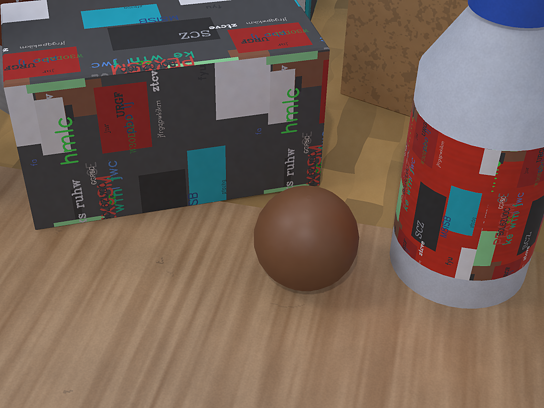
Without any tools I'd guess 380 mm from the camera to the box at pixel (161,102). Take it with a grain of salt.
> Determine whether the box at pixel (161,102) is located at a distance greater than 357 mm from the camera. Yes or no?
No.
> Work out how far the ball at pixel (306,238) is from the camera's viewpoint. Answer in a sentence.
The ball at pixel (306,238) is at a depth of 283 mm.
